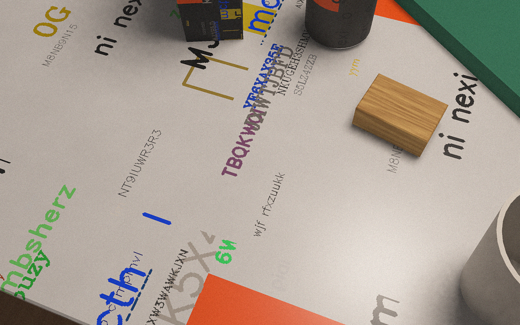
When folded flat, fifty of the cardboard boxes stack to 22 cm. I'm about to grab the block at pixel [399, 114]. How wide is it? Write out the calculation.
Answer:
Depth ≈ 41.0 cm
Edges: (363, 95), (434, 131)
Size in pixels = √((434 - 363)² + (131 - 95)²) = 80 px
Focal length ≈ 490 px
Real size = depth × size in pixels / focal length = 41.0 × 80 / 490 = 6.7 cm
